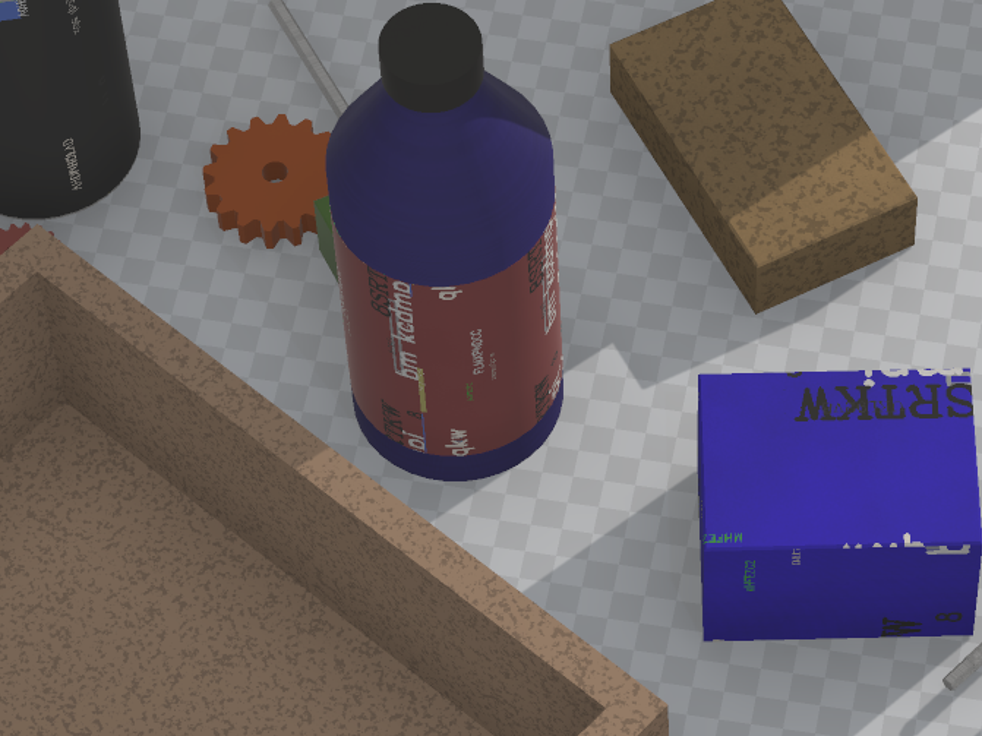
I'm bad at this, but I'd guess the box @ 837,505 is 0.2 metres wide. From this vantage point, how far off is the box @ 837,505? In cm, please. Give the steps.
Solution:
Actual size: about 8.4 cm
Edge pixels: (700, 507), (978, 501)
Size in pixels = sqrt((978 - 700)^2 + (507 - 501)^2) = 278 px
Focal length: about 4450 px
Distance = focal length * actual size / size in pixels = 4450 * 8.4 / 278 = 134.5 cm
